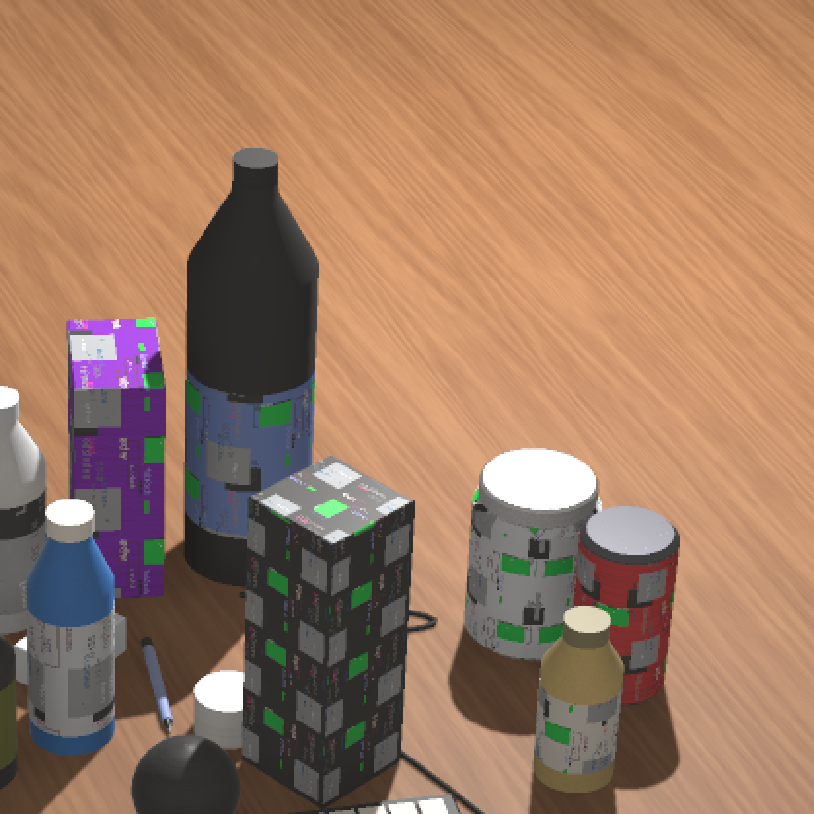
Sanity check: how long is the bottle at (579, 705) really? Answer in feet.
0.4 ft
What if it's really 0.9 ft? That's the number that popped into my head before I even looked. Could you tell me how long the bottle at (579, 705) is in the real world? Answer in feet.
0.4 ft
